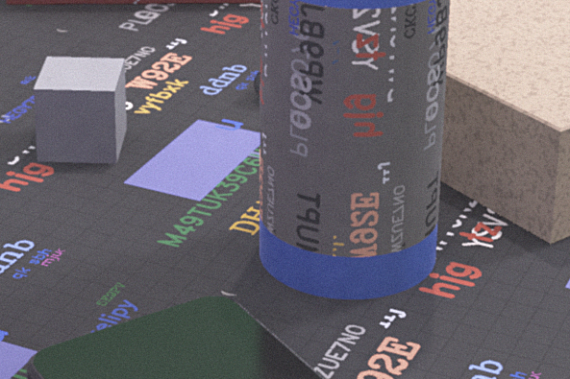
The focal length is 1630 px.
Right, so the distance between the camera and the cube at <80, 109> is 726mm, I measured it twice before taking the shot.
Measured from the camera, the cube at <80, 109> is 726mm away.
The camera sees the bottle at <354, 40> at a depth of 590mm.
